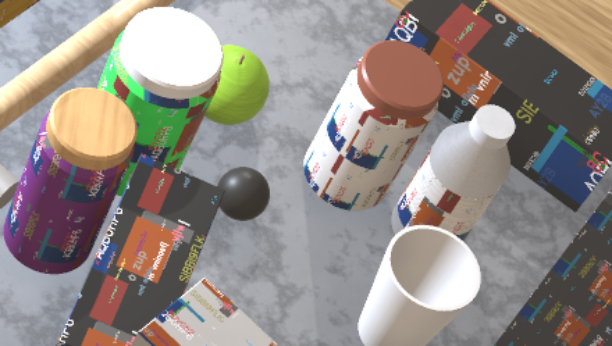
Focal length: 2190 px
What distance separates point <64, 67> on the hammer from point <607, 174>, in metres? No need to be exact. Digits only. 0.4
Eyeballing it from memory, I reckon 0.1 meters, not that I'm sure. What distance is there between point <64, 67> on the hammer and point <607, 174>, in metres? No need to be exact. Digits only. 0.4
